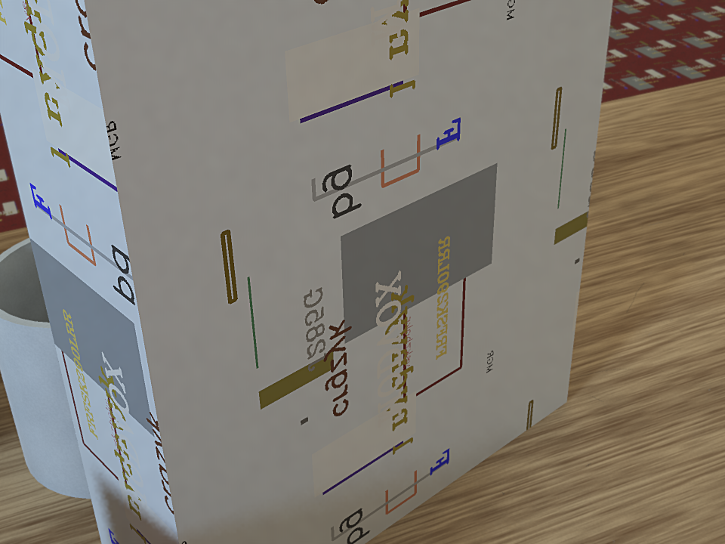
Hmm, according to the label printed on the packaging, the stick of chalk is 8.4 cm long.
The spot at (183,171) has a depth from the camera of 23 cm.
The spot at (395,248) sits 29 cm from the camera.
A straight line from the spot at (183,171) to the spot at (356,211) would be 6 cm long.
